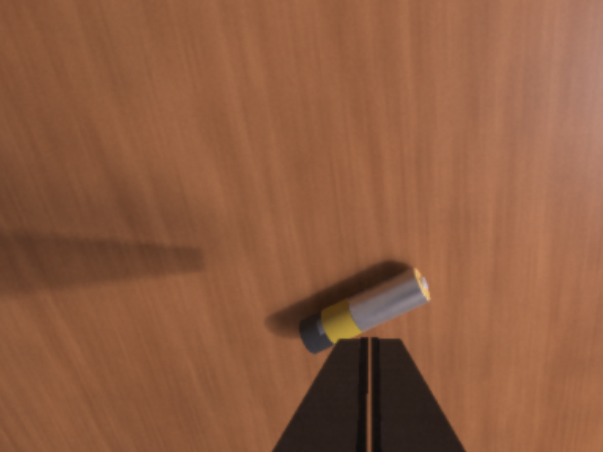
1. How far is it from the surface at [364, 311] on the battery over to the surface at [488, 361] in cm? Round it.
7
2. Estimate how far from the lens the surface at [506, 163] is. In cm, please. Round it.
16
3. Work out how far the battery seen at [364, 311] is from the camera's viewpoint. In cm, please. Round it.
17
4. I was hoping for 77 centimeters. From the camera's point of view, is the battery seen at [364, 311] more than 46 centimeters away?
no
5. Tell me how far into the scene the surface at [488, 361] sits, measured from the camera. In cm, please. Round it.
19
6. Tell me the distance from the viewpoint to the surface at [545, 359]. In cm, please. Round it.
19
